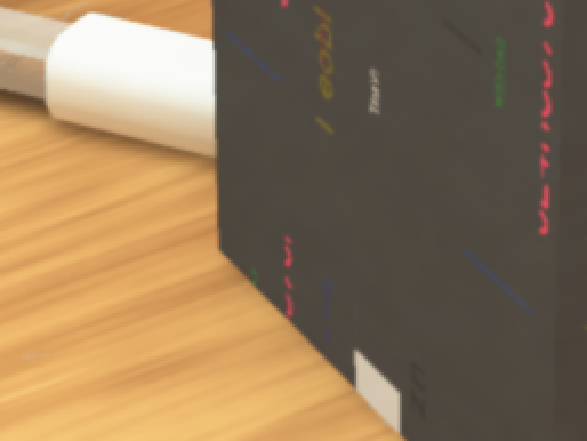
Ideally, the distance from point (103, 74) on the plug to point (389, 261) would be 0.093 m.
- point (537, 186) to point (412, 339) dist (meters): 0.048
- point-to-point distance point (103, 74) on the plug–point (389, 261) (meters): 0.089
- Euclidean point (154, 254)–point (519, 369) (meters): 0.093
